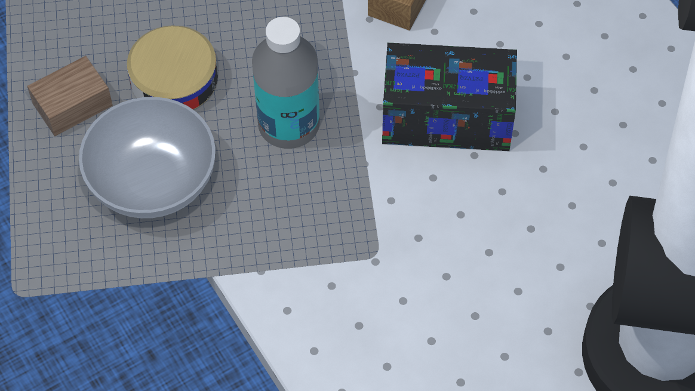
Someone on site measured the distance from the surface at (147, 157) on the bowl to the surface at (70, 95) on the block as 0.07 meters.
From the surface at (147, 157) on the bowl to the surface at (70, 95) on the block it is 0.07 meters.
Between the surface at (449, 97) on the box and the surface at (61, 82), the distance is 0.28 meters.
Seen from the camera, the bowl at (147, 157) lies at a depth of 1.15 meters.
